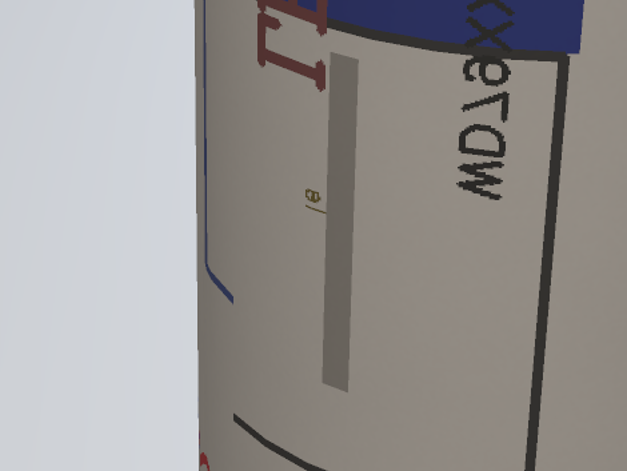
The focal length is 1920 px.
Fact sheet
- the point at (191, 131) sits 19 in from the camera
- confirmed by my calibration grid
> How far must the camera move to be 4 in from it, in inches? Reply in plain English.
Going by the figure you gave, it's 15 in.
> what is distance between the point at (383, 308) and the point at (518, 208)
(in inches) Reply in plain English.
I get 0.8 in.
